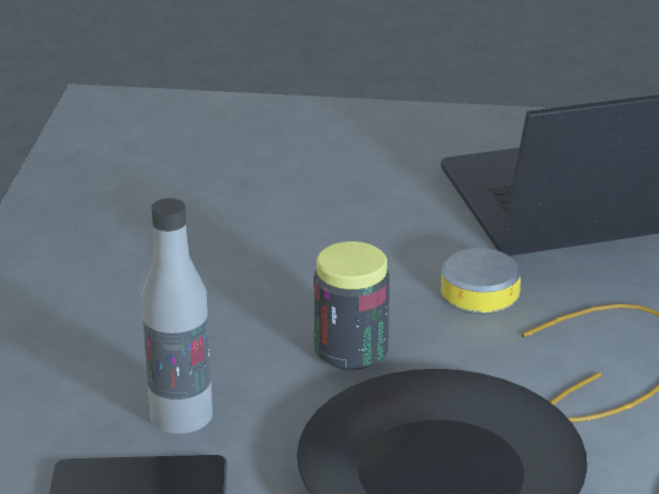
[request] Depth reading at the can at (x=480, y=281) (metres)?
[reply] About 1.74m
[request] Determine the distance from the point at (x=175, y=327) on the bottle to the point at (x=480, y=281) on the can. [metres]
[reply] About 0.38m
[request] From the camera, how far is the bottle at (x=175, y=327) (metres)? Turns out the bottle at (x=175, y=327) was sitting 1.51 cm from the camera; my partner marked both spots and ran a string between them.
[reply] About 1.51m, going by the photo. Is 1.51 cm a typo?
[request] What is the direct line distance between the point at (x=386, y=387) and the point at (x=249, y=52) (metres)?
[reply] About 2.93m
